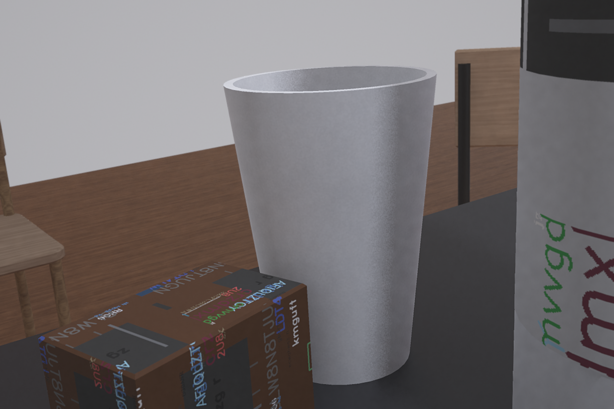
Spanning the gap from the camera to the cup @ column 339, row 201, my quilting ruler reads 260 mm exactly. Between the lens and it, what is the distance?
260 mm.
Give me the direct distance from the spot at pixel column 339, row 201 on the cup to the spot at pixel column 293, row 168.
20 mm.
